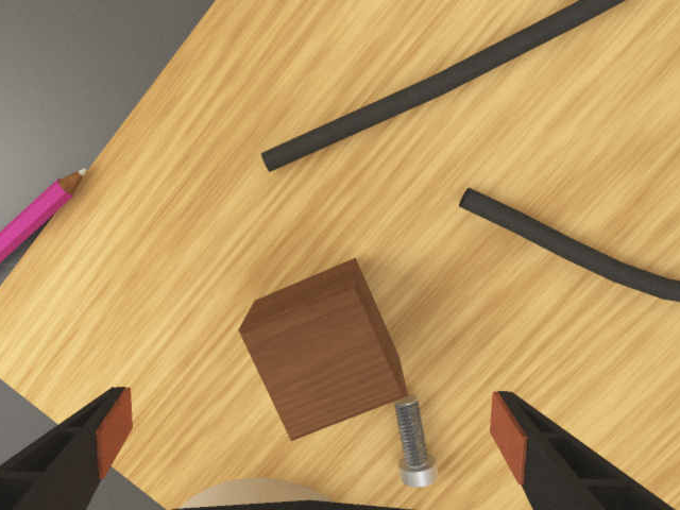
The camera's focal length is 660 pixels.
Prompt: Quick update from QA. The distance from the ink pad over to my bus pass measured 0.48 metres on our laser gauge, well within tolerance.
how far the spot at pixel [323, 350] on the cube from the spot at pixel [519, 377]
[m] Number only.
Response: 0.075

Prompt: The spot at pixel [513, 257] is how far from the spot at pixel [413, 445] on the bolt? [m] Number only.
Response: 0.068

